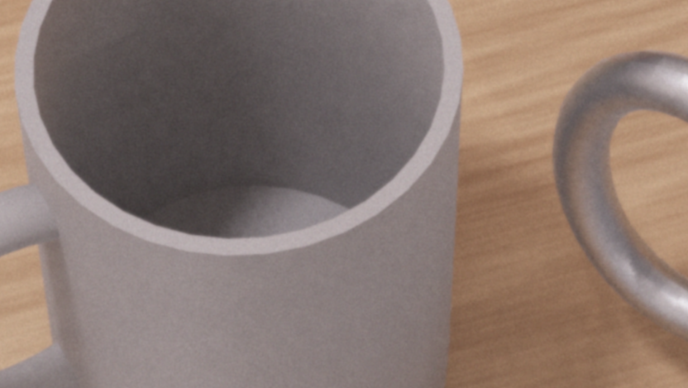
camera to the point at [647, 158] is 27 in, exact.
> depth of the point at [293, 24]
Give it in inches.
24.7 in.
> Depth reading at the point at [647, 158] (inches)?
27 in.
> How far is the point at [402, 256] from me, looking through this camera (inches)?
22.9 in.
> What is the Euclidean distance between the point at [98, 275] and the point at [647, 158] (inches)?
5.8 in.
